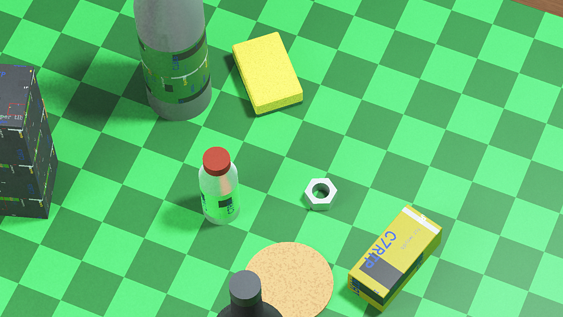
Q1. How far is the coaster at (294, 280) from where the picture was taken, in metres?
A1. 2.03 meters

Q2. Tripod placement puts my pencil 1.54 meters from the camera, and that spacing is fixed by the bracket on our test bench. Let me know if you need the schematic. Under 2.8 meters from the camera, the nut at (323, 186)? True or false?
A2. true

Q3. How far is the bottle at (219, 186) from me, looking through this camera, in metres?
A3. 2 meters

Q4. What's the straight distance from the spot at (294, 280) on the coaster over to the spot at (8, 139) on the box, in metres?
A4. 0.35 meters

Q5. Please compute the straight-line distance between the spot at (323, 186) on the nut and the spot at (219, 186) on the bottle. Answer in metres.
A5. 0.14 meters

